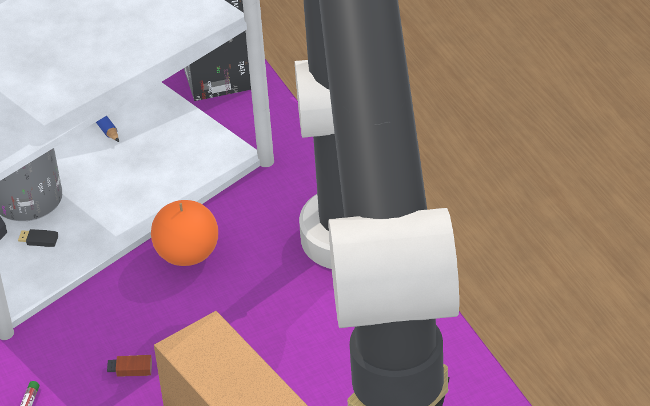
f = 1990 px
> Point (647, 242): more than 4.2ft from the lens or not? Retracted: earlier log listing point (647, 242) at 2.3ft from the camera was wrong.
Yes.
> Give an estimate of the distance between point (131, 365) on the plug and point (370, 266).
About 2.2ft.
